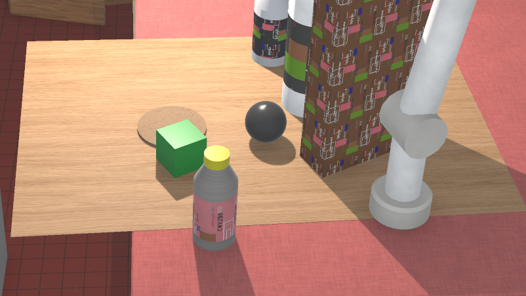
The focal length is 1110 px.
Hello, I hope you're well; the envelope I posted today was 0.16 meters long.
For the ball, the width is 0.06 meters.
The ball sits 1.47 meters from the camera.
